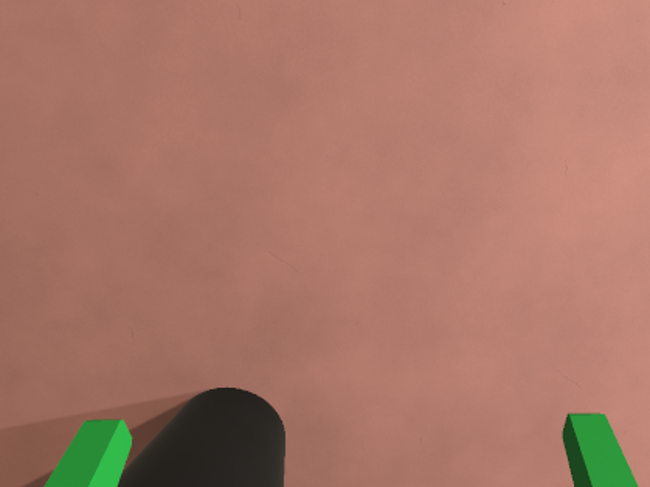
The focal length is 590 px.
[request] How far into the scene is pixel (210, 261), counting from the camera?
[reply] 0.29 m
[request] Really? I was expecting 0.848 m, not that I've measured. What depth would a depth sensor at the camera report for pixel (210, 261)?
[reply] 0.29 m
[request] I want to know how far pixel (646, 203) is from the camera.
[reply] 0.266 m
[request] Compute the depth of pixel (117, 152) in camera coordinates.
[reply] 0.282 m
